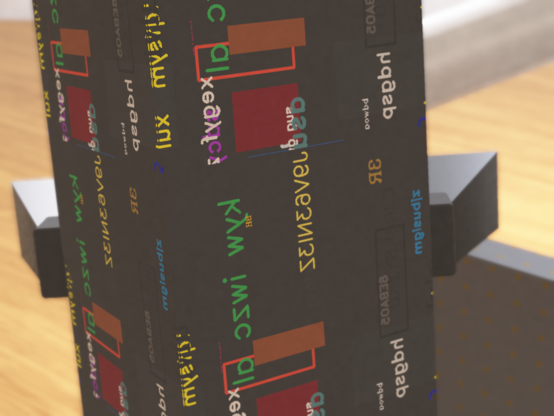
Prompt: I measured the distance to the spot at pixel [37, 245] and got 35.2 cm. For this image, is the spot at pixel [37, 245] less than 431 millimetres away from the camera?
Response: yes

